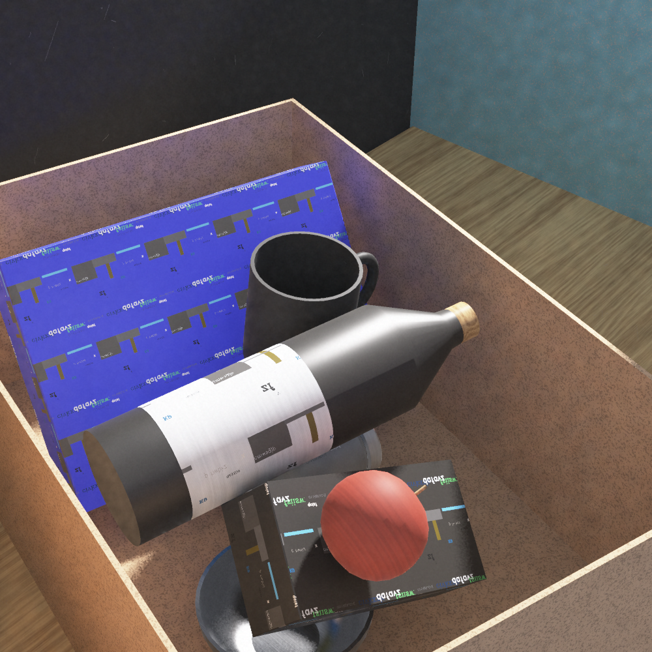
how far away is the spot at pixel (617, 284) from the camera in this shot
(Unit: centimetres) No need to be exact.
roughly 131 cm
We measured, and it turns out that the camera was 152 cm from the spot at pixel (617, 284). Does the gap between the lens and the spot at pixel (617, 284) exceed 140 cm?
yes
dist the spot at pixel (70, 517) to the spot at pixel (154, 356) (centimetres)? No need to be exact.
roughly 28 cm
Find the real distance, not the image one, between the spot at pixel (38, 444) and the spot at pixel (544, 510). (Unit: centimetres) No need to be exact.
roughly 53 cm
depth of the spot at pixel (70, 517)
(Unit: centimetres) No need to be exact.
roughly 89 cm
